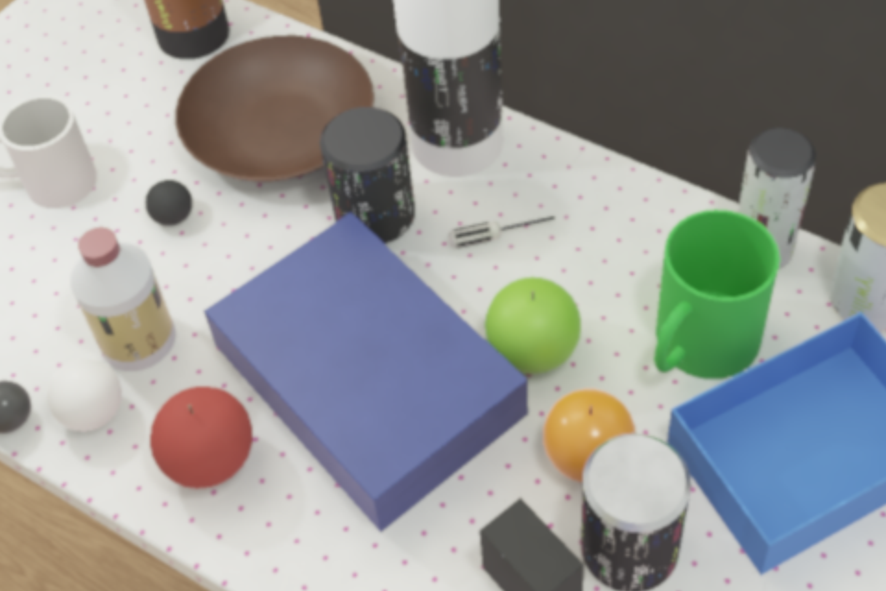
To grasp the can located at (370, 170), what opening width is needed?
approximately 0.07 m
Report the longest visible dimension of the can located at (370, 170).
approximately 0.112 m
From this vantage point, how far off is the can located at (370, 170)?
approximately 1.1 m
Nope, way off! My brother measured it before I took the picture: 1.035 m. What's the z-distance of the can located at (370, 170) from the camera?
1.035 m
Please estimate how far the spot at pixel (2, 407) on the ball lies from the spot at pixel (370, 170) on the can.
approximately 0.323 m
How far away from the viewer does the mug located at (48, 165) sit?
approximately 1.107 m
